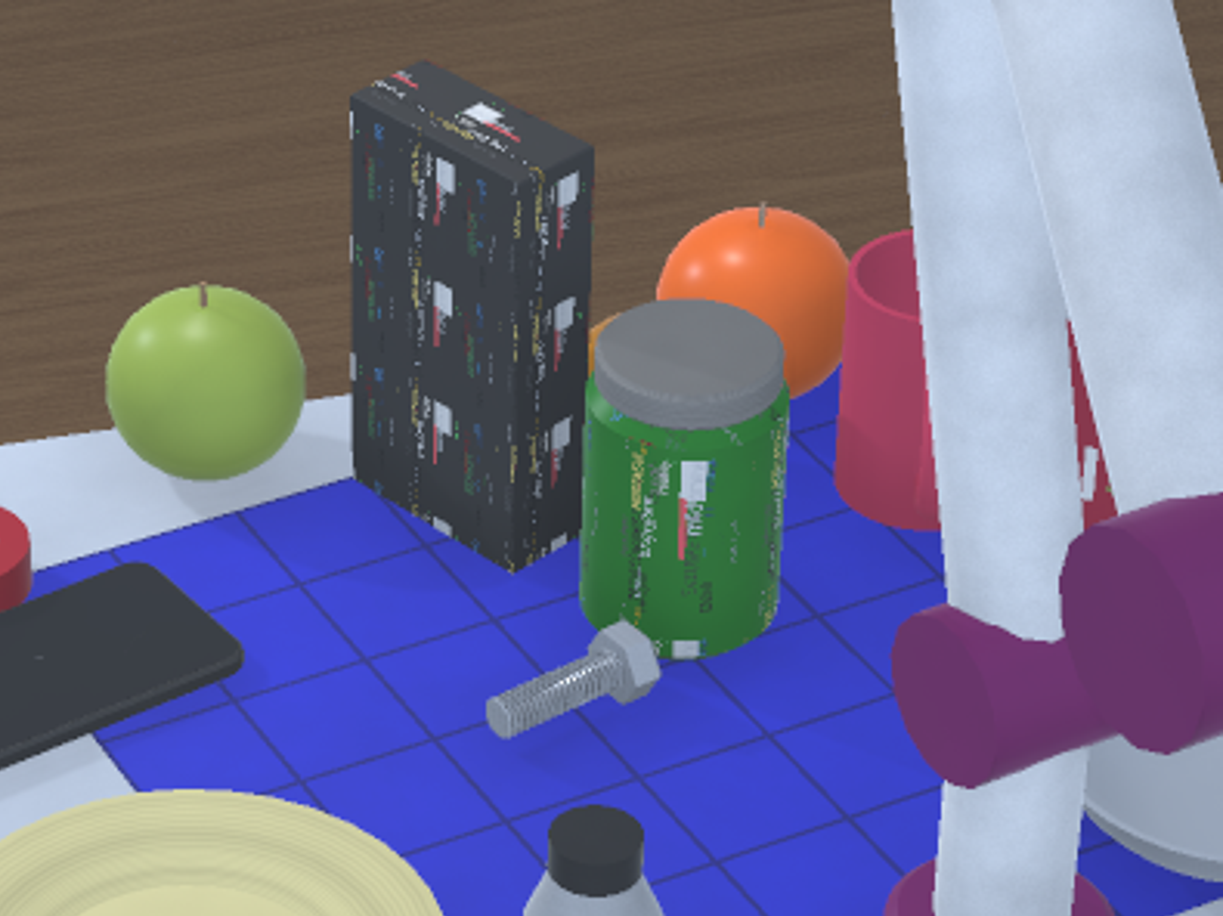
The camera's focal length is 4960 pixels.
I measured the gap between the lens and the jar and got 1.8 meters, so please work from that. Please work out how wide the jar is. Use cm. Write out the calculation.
Distance = 180.0 cm (given)
Edge pixels: (582, 474), (783, 484)
Apparent size = sqrt((783 - 582)**2 + (484 - 474)**2) = 201 px
Physical size = distance * apparent size / focal length = 180.0 * 201 / 4960 = 7.3 cm
